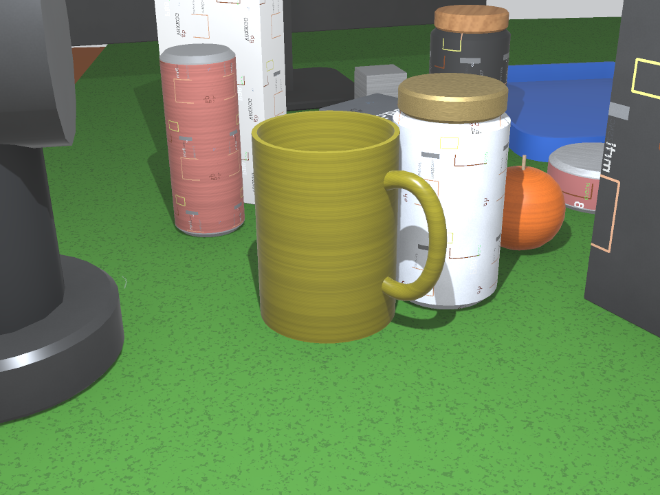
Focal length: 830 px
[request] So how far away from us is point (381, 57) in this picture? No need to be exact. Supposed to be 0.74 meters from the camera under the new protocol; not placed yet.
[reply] I'd estimate 1.19 meters.
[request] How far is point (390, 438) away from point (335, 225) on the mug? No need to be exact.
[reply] It's about 0.12 meters.
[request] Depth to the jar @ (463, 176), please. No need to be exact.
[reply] Approximately 0.47 meters.
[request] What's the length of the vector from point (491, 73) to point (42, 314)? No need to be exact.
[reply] About 0.44 meters apart.
